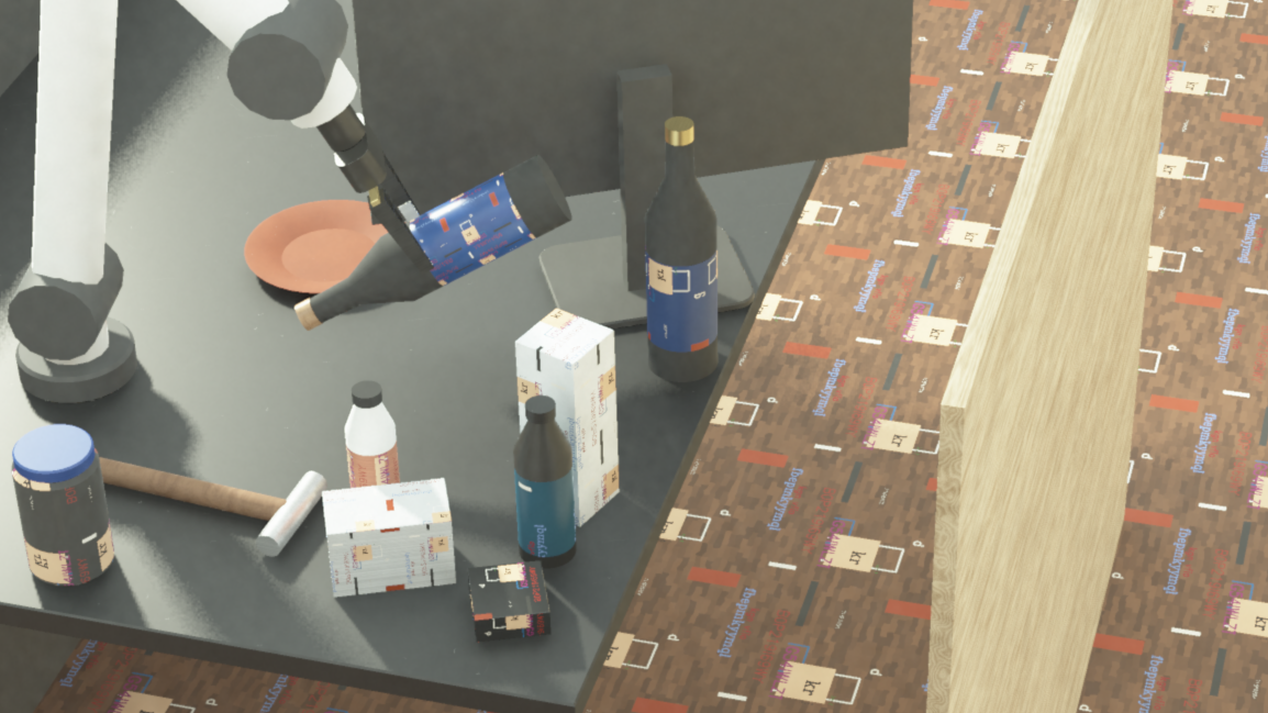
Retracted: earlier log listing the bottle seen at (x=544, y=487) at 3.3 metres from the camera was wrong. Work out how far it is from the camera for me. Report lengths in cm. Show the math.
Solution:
Physical size ≈ 5.6 cm
Endpoints: (516, 483), (573, 480)
Apparent size = √((573 - 516)² + (483 - 480)²) = 57 px
Focal length ≈ 3010 px
Distance from the camera = focal length × physical size / apparent size = 3010 × 5.6 / 57 = 295.7 cm
